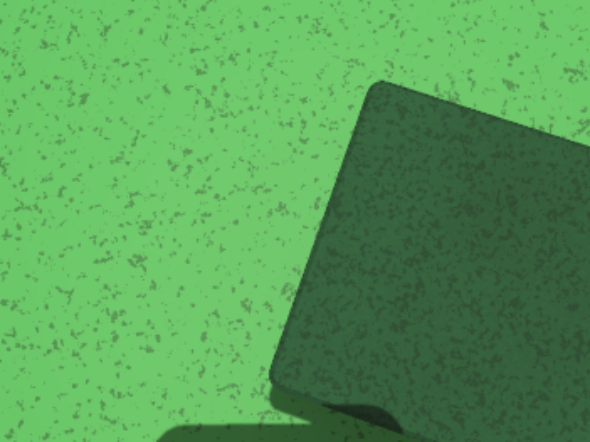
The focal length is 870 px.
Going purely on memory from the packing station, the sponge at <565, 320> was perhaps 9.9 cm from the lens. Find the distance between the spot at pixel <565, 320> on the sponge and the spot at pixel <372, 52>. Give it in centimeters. 7.4
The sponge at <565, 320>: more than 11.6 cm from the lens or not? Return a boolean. True
